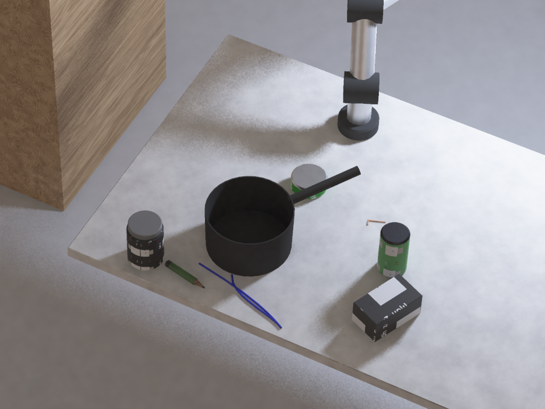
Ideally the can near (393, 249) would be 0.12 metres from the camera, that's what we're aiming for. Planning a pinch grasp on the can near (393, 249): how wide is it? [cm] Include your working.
Distance ≈ 483.3 cm
Edges: (379, 248), (407, 251)
Size in pixels = √((407 - 379)² + (251 - 248)²) = 28 px
Focal length ≈ 2200 px
Physical size = distance × size in pixels / focal length = 483.3 × 28 / 2200 = 6.2 cm
